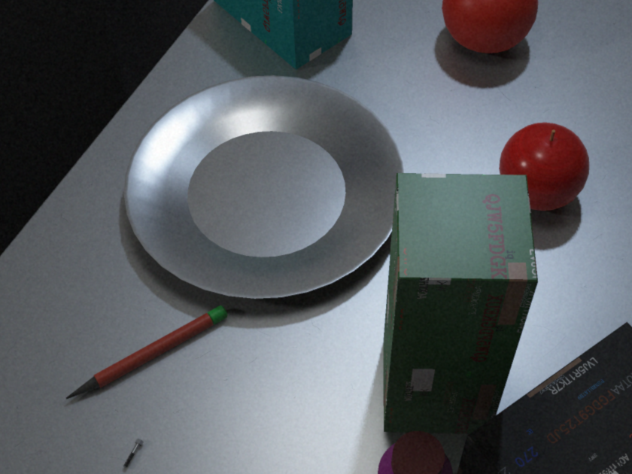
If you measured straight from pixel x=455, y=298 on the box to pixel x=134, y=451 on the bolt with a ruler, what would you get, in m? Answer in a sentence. As the crow flies, pixel x=455, y=298 on the box to pixel x=134, y=451 on the bolt is 0.263 m.
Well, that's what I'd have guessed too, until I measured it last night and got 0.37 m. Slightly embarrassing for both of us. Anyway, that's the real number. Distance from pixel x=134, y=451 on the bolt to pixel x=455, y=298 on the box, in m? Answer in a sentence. The 3D distance between pixel x=455, y=298 on the box and pixel x=134, y=451 on the bolt comes to 0.37 m.
